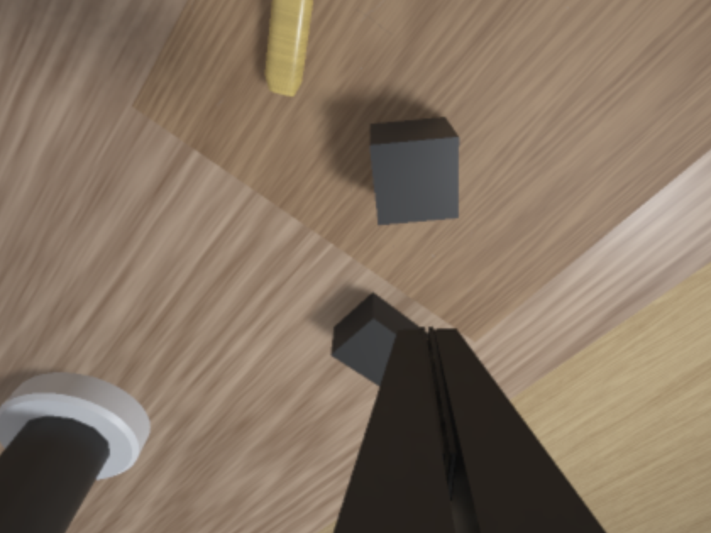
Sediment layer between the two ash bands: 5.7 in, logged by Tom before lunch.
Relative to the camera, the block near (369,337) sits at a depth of 9.4 in.
